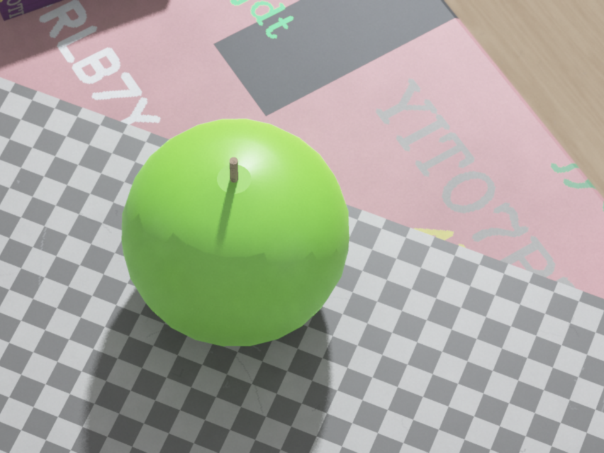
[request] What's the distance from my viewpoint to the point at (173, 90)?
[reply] Looks like 67.4 centimetres.
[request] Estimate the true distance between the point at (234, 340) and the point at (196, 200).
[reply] It's about 4.5 centimetres.
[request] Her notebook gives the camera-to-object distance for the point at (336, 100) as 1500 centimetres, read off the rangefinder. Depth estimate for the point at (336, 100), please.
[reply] About 67.3 centimetres, going by the photo. Is 1500 centimetres a typo?
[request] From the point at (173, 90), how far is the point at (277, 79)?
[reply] Around 3.5 centimetres, point to point.
